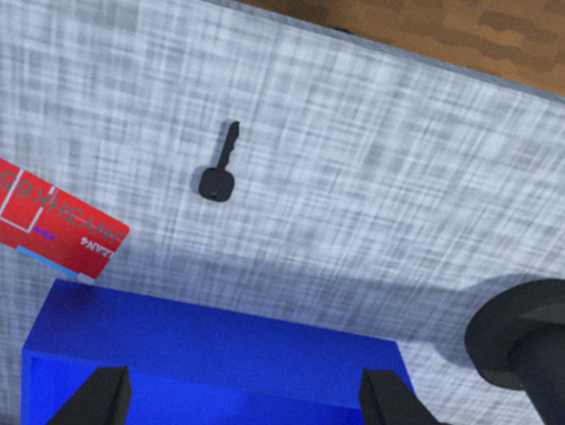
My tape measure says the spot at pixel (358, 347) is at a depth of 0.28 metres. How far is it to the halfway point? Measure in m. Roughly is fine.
0.14 metres
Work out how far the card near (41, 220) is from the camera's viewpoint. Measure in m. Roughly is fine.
approximately 0.23 metres
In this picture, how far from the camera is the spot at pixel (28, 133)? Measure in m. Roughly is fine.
approximately 0.21 metres
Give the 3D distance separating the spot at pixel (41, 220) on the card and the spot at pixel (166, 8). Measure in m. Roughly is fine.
approximately 0.12 metres
